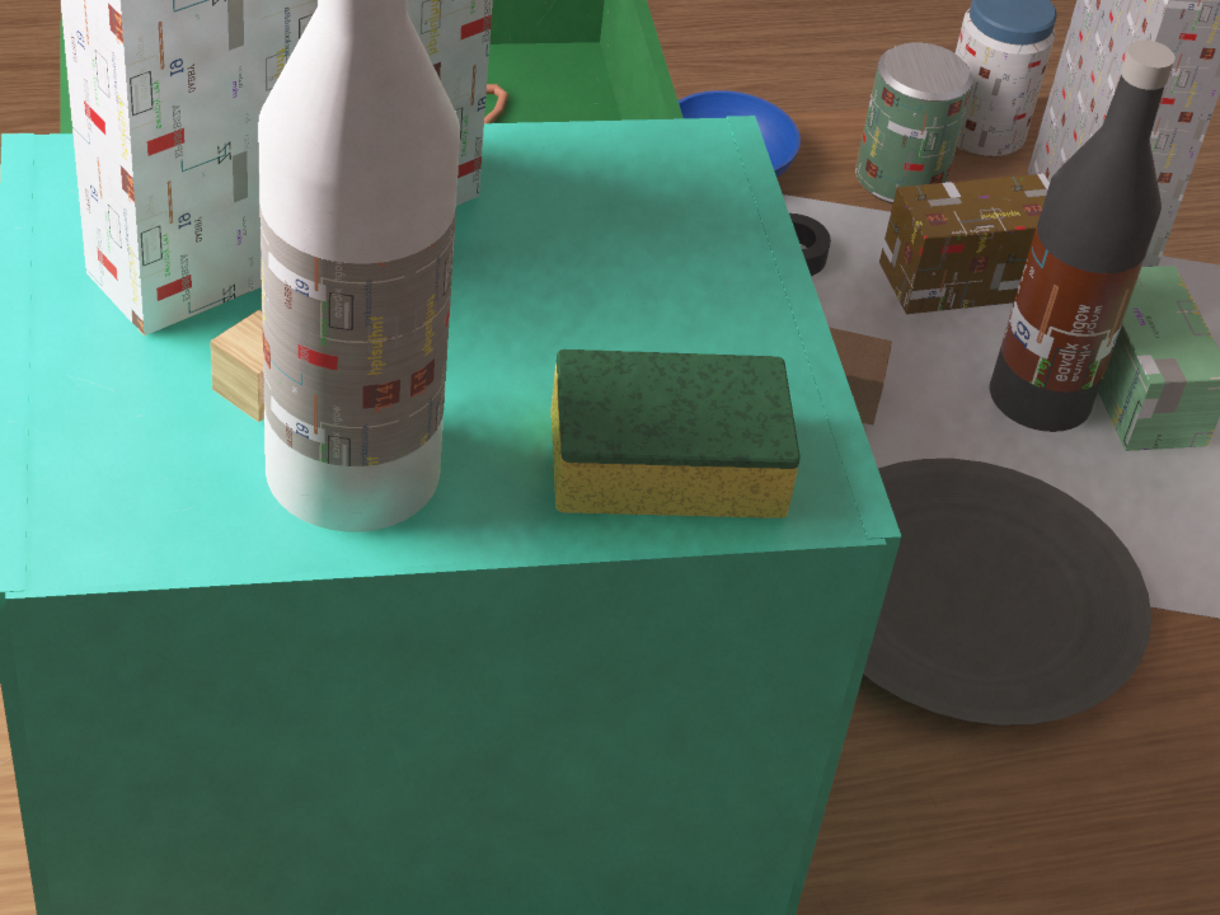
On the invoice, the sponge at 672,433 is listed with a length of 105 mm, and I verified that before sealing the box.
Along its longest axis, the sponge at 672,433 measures 105 mm.
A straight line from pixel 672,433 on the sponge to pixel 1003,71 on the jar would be 897 mm long.
